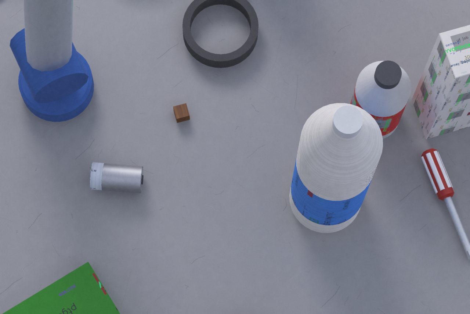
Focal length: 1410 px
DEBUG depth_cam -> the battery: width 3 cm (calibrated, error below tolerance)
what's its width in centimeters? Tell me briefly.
3 cm
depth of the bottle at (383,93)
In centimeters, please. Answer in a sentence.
That's 152 cm.
